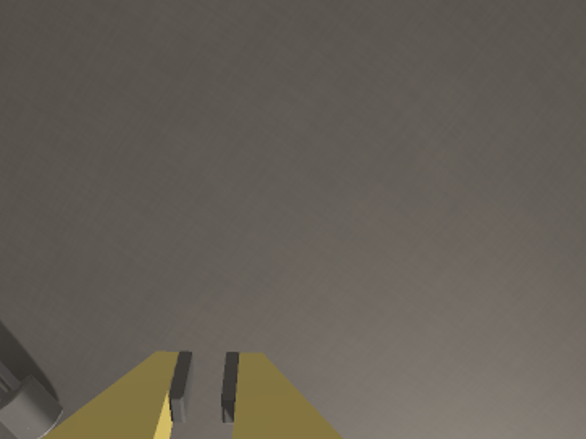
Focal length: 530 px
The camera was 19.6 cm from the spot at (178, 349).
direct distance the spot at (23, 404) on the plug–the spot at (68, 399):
2.4 cm
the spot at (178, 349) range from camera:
19.6 cm
